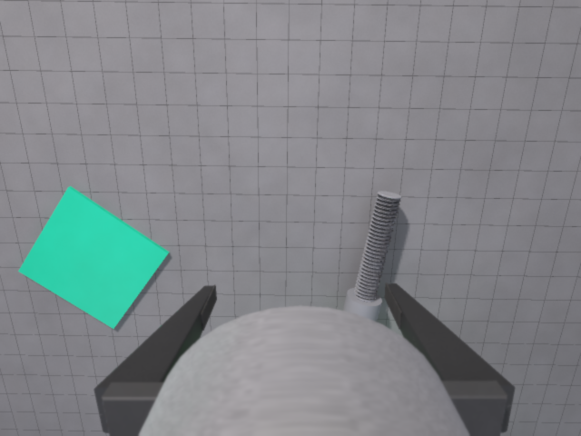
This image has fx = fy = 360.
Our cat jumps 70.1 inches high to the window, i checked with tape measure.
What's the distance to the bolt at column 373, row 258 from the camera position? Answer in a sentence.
The range from the camera to the bolt at column 373, row 258 is 9.5 inches.

